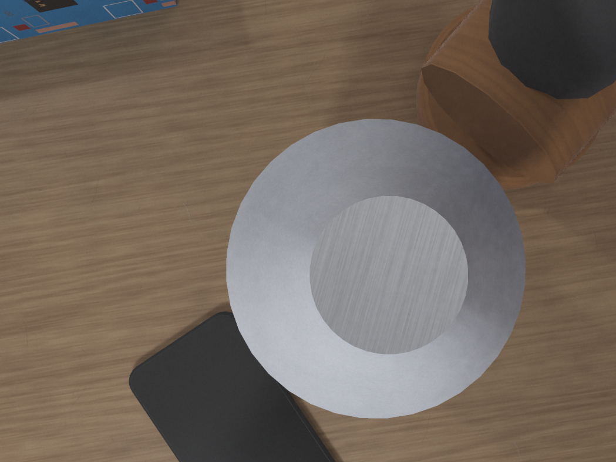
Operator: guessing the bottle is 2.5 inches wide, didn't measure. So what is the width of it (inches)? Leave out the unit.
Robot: 3.4
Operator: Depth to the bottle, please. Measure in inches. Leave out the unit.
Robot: 5.6
